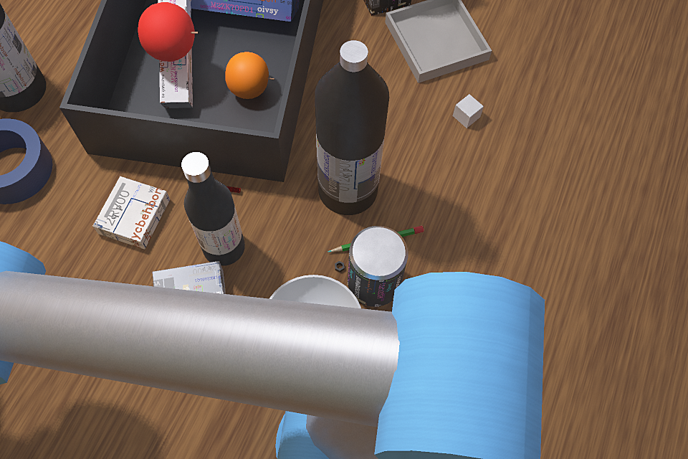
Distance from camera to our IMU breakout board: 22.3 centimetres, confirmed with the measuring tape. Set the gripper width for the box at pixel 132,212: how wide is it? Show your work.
Depth ~ 99.6 cm
Edge pixels: (106, 199), (156, 224)
Apparent size = sqrt((156 - 106)**2 + (224 - 199)**2) = 56 px
Focal length ~ 710 px
Actual size = depth * apparent size / focal length = 99.6 * 56 / 710 = 7.9 cm
